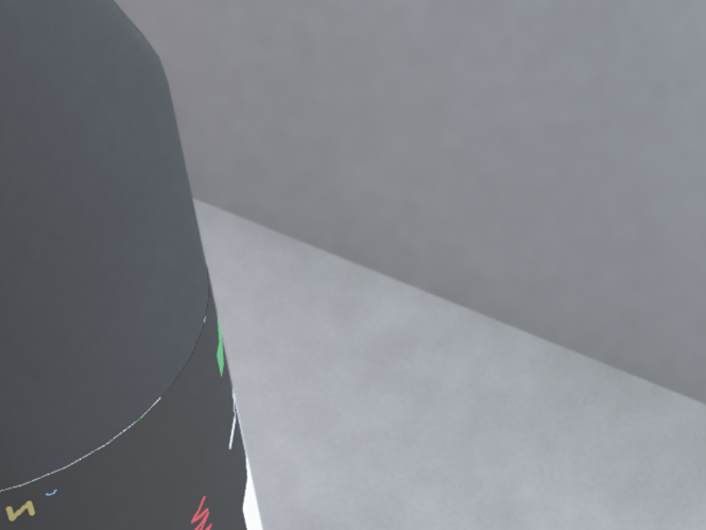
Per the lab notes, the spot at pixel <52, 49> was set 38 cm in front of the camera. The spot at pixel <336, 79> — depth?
68.5 cm

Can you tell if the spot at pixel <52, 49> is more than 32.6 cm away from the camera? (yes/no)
Yes

